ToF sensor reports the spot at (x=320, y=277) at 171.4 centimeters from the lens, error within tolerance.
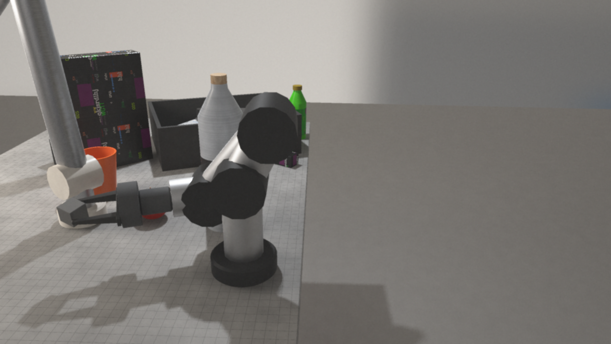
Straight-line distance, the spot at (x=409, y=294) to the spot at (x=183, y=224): 115.5 centimeters.
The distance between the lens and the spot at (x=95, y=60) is 81.1 centimeters.
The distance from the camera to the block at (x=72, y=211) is 53.5 centimeters.
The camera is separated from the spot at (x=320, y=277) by 171.4 centimeters.
